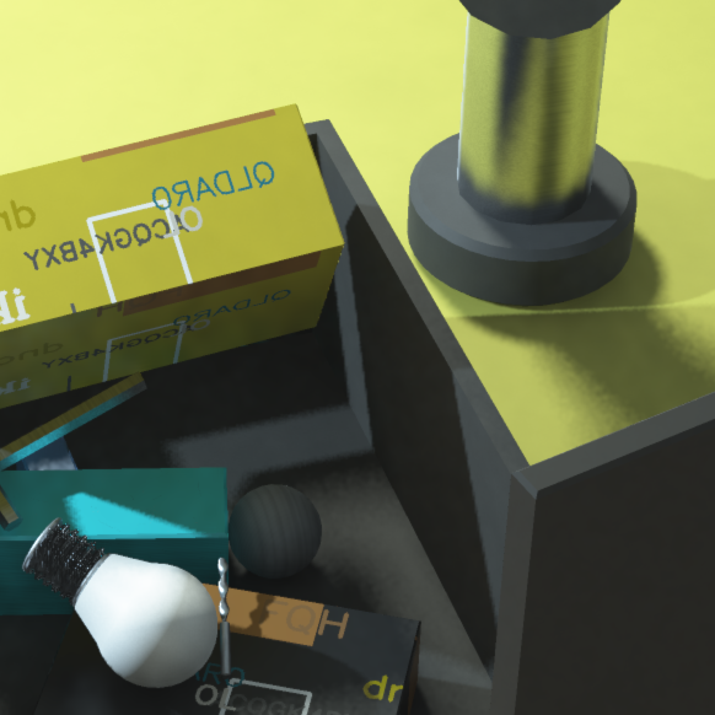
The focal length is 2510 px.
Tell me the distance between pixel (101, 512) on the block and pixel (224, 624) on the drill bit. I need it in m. roughly 0.079 metres
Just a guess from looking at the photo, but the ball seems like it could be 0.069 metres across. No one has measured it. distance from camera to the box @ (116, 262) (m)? roughly 0.977 metres
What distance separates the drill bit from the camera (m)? roughly 0.989 metres
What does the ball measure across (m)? roughly 0.039 metres
